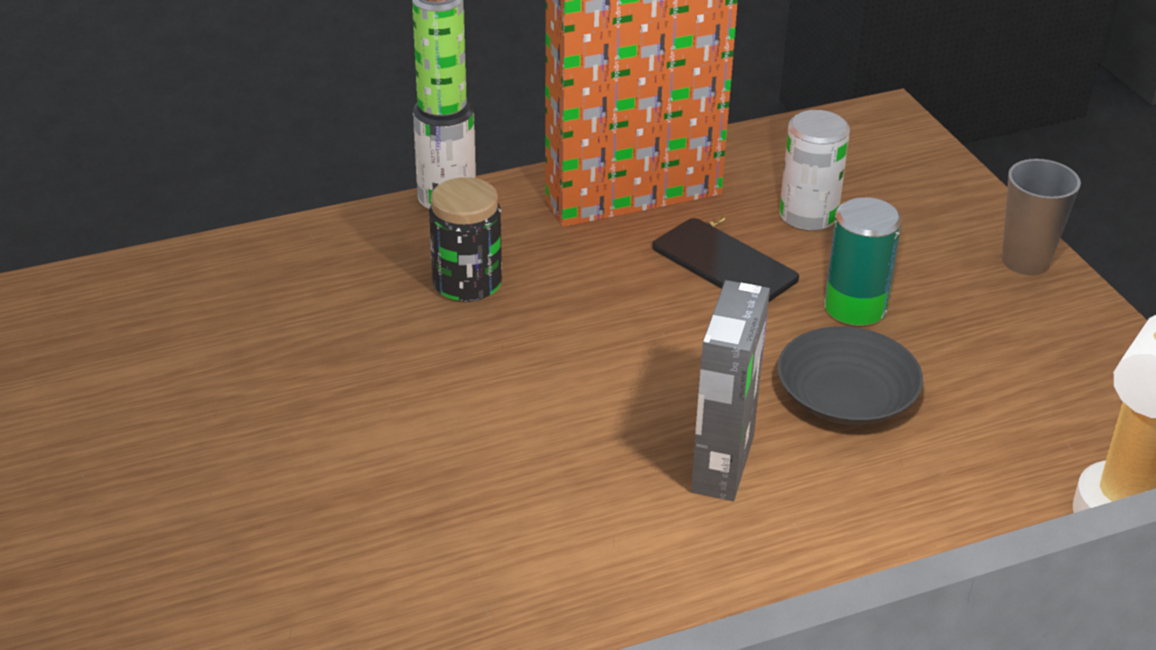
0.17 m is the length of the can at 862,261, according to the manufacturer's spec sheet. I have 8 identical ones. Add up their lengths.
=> That comes to 1.36 m.
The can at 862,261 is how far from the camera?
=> The z-distance from the camera to the can at 862,261 is 2.15 m.
